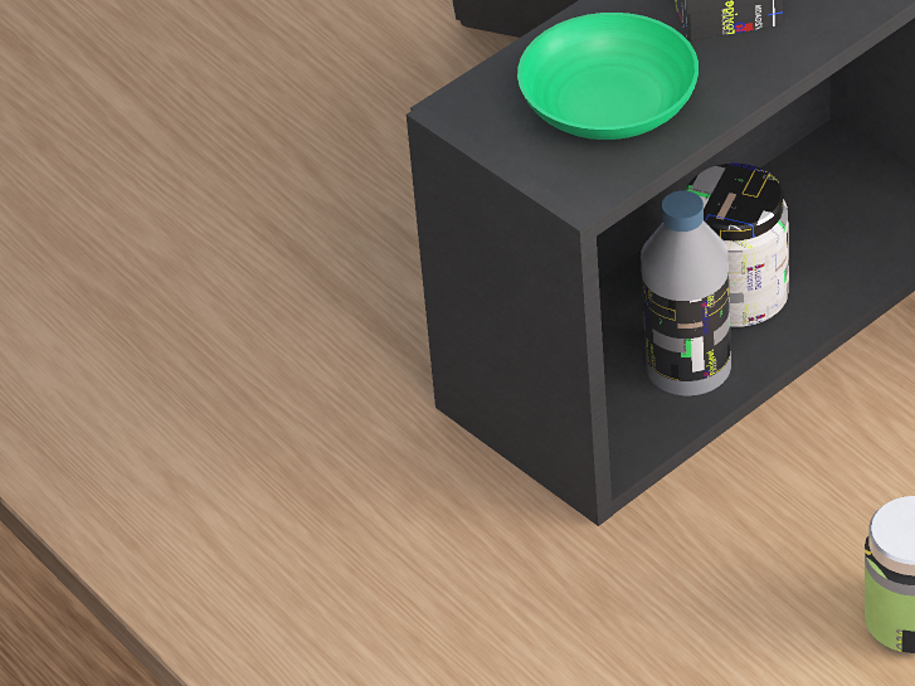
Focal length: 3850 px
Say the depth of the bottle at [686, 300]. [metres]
2.8 m.
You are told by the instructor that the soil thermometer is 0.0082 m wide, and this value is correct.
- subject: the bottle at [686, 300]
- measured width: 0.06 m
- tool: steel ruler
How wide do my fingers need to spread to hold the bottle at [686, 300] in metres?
0.06 m.
